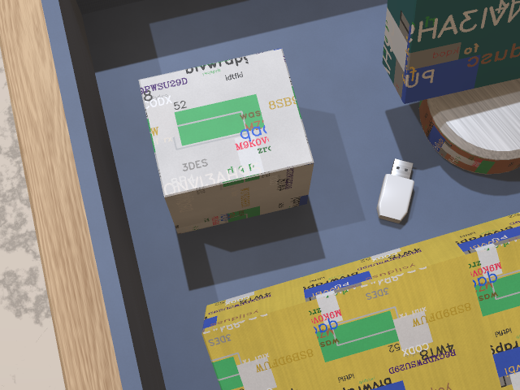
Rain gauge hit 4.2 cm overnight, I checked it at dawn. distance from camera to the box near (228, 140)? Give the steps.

Physical span ≈ 8.3 cm
Edges: (155, 157), (302, 123)
Apparent span = √((302 − 155)² + (157 − 123)²) = 151 px
Focal length ≈ 850 px
Depth = focal length × physical span ÷ apparent span = 850 × 8.3 ÷ 151 = 46.7 cm
